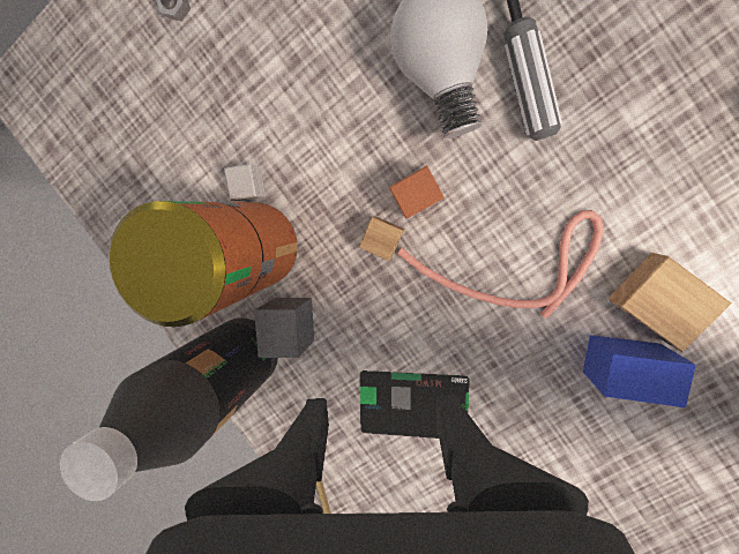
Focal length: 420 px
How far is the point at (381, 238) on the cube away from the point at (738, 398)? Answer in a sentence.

A string stretched from the point at (381, 238) on the cube to the point at (738, 398) would measure 27.7 centimetres.

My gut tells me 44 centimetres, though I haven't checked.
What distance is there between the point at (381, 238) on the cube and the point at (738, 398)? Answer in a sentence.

Going straight from the point at (381, 238) on the cube to the point at (738, 398) covers 27.7 centimetres.

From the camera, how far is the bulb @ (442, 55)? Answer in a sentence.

The scene depth at the bulb @ (442, 55) is 24 centimetres.

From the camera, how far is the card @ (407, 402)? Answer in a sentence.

Relative to the camera, the card @ (407, 402) sits at a depth of 33.3 centimetres.

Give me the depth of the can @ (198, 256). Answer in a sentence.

Seen from the camera, the can @ (198, 256) lies at a depth of 20.8 centimetres.

